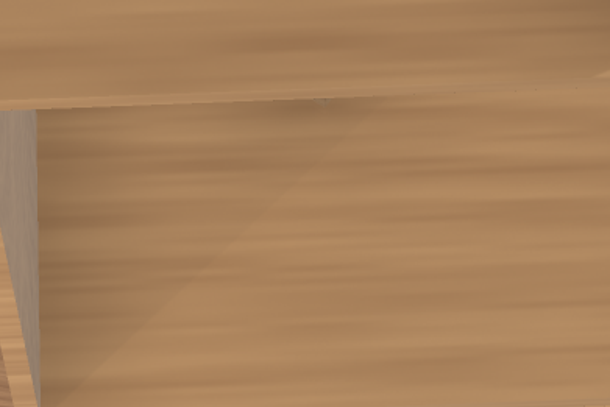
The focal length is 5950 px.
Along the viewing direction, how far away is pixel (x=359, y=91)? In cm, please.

137 cm

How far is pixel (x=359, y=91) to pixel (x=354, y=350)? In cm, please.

22 cm

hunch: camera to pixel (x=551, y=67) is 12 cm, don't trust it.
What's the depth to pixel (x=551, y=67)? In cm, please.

137 cm

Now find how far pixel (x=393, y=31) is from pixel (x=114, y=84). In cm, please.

7 cm

